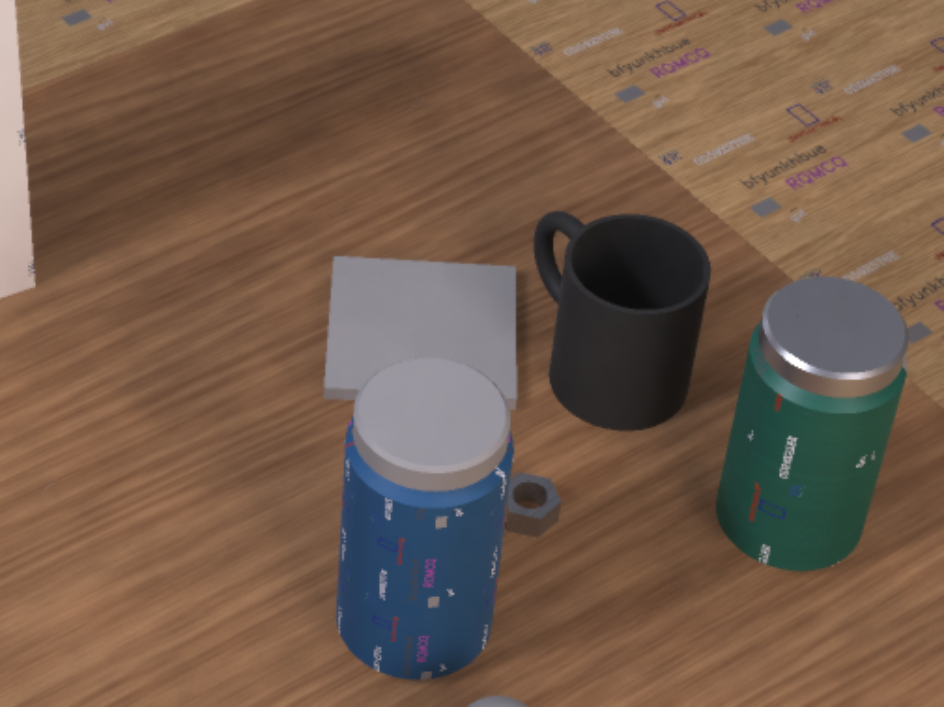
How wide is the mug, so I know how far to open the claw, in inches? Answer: About 2.7 in
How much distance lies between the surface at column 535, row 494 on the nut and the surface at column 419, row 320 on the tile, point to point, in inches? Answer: About 4.9 in
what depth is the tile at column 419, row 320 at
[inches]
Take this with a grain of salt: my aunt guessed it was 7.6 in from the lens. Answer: About 47.6 in
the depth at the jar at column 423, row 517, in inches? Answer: About 38.5 in
